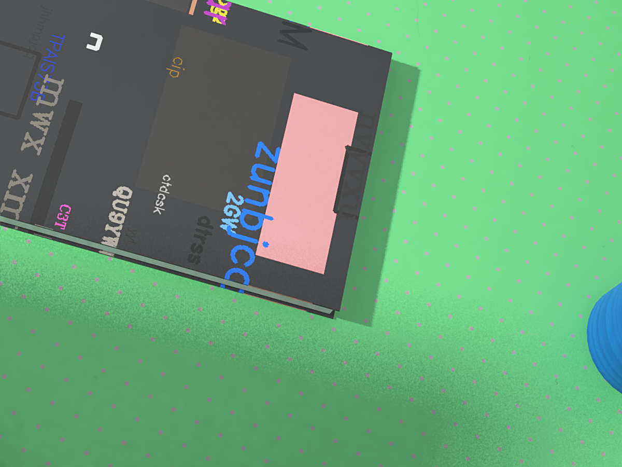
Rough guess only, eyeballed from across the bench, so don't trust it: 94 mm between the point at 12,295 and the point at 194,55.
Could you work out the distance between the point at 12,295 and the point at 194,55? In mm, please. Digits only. 131
